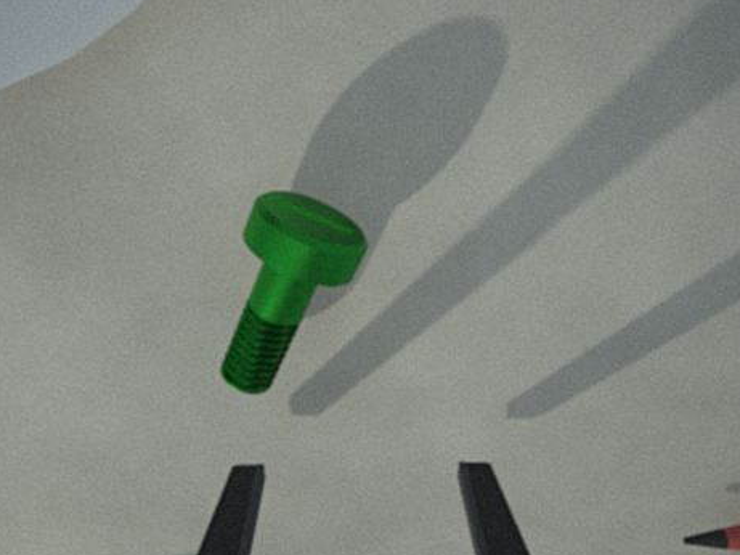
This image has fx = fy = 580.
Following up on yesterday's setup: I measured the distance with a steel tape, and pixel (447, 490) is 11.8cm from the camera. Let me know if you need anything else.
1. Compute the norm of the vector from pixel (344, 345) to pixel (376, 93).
4.3cm
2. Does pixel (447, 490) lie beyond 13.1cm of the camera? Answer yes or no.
no
